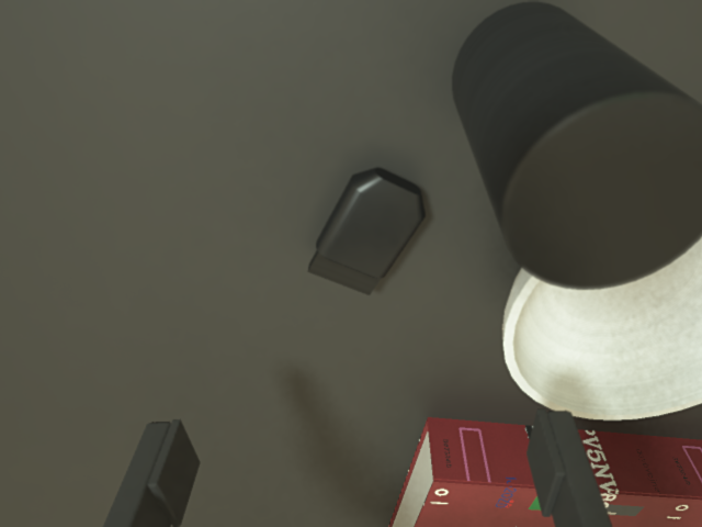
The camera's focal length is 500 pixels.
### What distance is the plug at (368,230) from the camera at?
158 mm

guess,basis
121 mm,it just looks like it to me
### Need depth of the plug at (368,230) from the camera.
158 mm

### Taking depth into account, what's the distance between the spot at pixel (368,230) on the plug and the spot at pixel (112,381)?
142 mm

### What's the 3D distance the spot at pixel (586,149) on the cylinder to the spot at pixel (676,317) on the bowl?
142 mm

